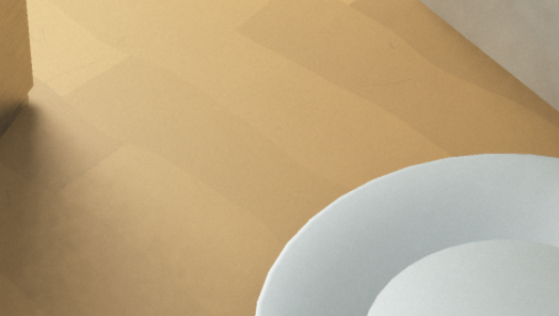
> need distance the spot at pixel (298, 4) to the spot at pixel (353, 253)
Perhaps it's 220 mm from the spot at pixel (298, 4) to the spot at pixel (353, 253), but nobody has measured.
237 mm
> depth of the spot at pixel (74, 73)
1178 mm
